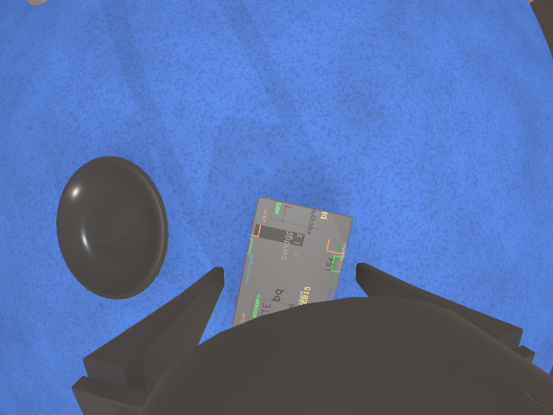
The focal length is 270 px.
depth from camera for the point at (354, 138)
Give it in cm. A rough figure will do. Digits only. 17
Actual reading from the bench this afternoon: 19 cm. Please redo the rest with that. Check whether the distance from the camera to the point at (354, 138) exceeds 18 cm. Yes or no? Yes.
